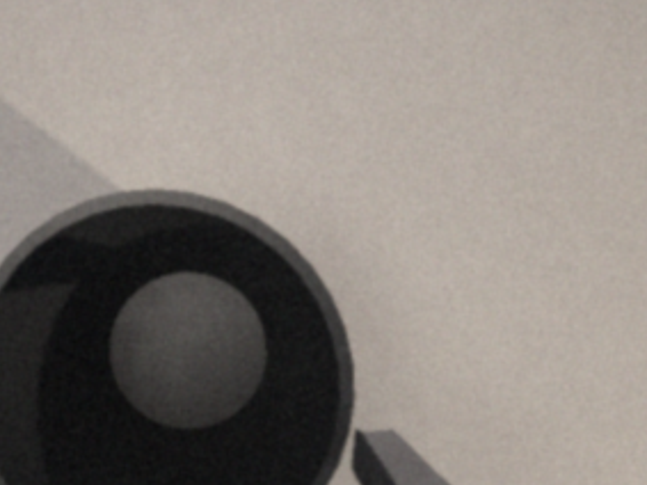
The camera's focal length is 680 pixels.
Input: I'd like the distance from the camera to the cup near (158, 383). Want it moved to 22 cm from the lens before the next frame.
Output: 21.4 cm.
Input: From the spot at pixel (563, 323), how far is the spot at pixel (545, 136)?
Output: 6.6 cm.
